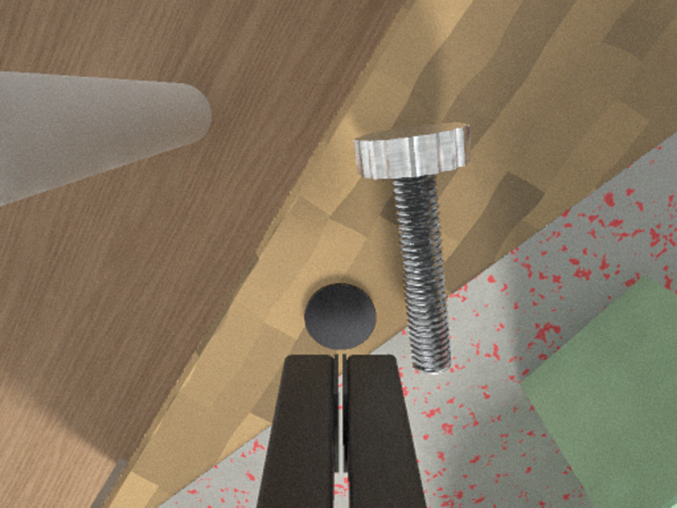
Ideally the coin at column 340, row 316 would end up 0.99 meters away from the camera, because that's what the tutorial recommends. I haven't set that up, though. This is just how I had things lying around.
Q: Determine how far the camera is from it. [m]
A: 0.15 meters.
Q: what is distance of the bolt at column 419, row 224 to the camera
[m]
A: 0.123 meters.
